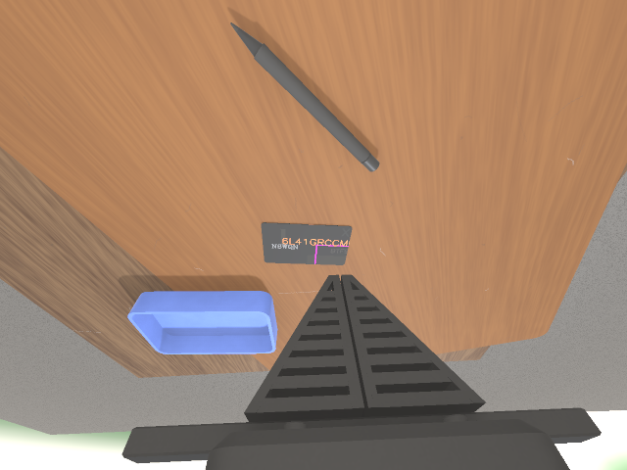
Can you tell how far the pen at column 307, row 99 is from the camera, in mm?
approximately 160 millimeters
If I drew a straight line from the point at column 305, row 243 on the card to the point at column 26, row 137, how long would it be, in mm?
approximately 224 millimeters
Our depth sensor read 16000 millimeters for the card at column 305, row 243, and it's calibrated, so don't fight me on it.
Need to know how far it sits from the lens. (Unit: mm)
Roughly 252 millimeters. The 16000 millimeters figure must have the wrong number or unit.
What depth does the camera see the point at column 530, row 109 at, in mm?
approximately 174 millimeters
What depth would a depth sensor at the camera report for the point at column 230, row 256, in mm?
approximately 263 millimeters
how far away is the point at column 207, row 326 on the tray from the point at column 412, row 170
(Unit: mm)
approximately 321 millimeters
